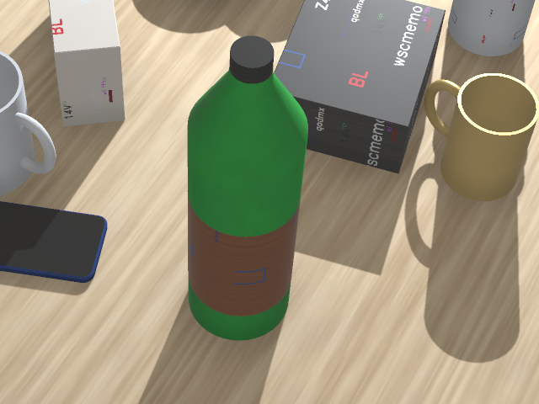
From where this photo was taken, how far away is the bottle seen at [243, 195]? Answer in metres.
0.906

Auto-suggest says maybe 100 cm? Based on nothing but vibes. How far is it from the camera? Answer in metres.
0.906

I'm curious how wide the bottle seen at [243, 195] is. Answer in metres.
0.085

